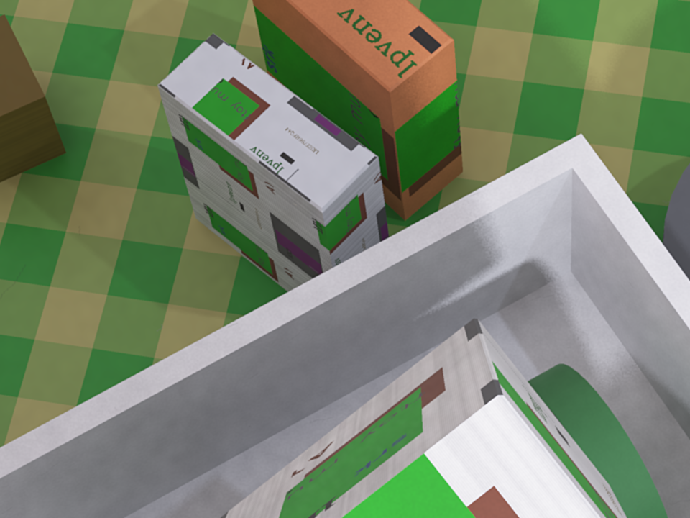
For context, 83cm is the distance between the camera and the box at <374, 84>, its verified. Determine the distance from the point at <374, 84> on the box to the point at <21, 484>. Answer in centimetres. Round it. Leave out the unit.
19

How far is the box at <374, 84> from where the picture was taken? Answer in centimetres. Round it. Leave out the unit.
83

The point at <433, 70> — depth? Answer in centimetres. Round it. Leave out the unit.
84

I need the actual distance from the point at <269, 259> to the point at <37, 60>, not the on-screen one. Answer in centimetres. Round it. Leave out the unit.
15

